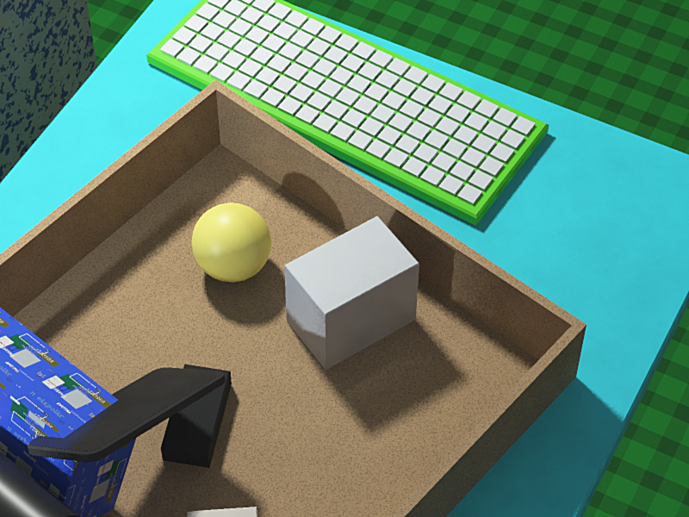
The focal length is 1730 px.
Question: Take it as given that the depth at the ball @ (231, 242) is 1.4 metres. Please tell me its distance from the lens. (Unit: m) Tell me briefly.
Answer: The range from the camera to the ball @ (231, 242) is 1.4 metres.

